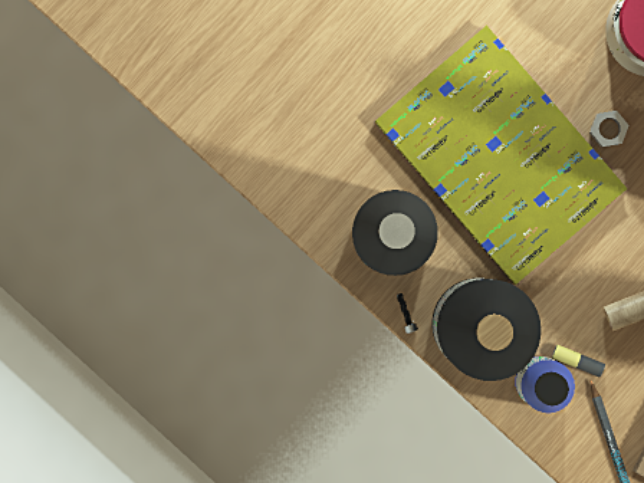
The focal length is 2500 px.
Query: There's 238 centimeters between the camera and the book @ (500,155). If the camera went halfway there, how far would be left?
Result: That comes to 119 centimeters.
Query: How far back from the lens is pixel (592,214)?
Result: 238 centimeters.
